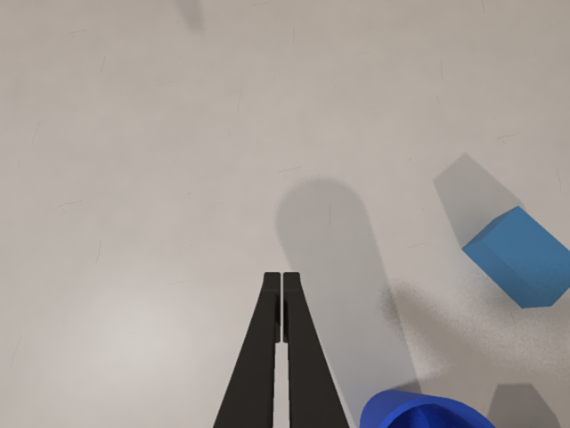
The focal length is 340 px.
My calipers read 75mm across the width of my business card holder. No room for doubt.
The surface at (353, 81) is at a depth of 313mm.
